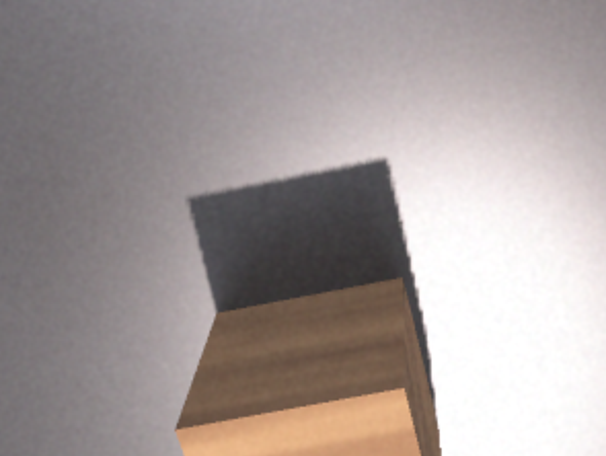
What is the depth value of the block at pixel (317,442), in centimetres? 10.3 centimetres
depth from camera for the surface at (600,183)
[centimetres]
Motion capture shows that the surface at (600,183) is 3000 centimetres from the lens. That 3000 centimetres doesn't fit this picture. I'd estimate 11.4 centimetres.
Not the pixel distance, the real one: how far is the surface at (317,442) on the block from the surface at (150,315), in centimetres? 3.5 centimetres
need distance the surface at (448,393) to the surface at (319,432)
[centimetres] 3.2 centimetres
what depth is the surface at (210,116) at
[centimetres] 11.5 centimetres
